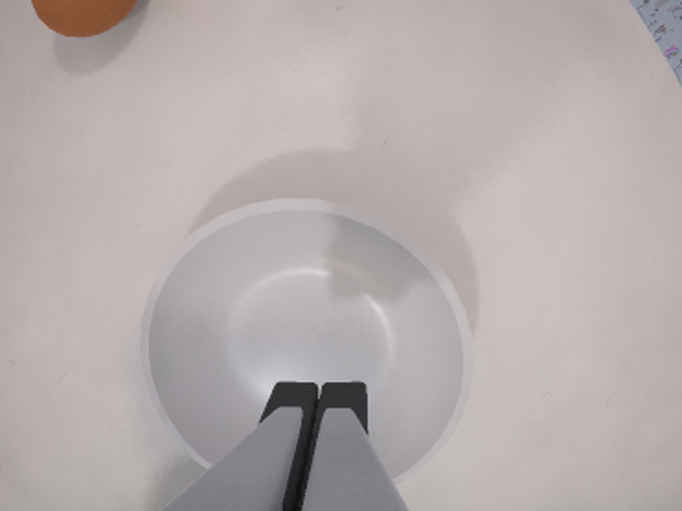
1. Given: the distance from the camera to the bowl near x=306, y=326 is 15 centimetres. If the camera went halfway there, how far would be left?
7.5 centimetres
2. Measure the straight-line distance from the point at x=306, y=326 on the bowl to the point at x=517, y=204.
~9.2 centimetres
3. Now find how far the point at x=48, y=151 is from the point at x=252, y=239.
~11 centimetres
